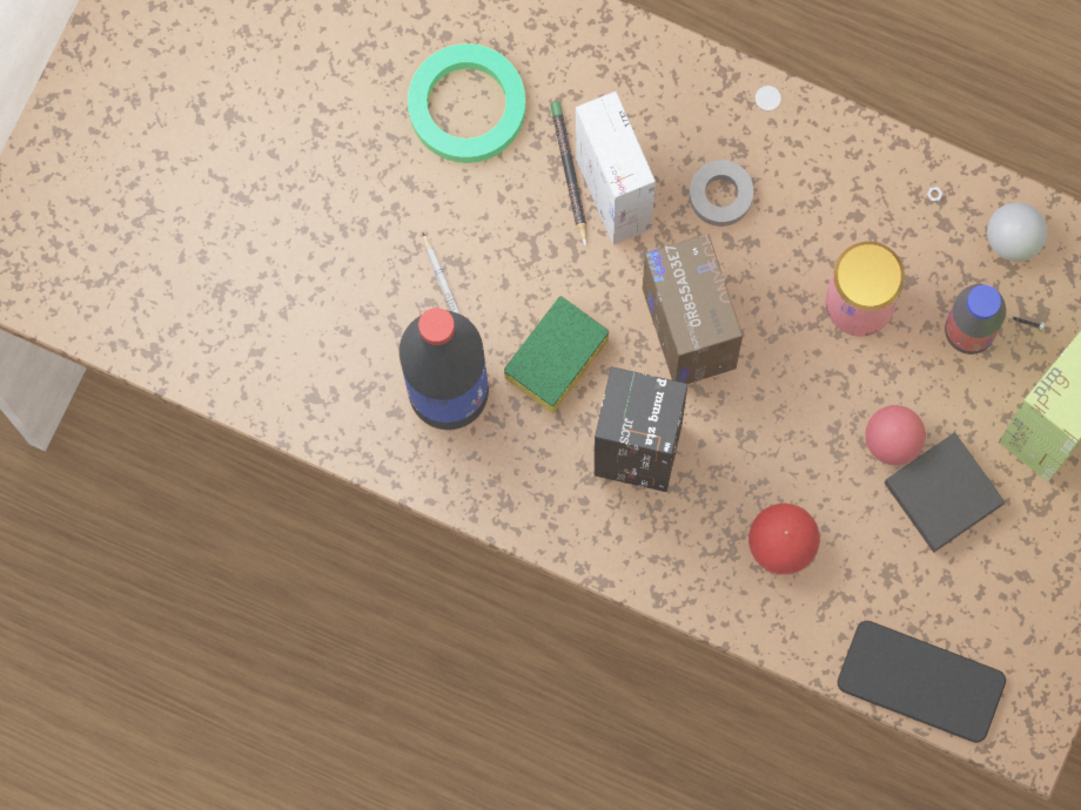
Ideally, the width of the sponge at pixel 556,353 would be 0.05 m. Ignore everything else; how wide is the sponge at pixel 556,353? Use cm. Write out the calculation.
Depth ≈ 348.5 cm
Endpoints: (529, 334), (582, 373)
Apparent size = √((582 − 529)² + (373 − 334)²) = 66 px
Focal length ≈ 3720 px
True size = depth × apparent size ÷ focal length = 348.5 × 66 ÷ 3720 = 6.2 cm
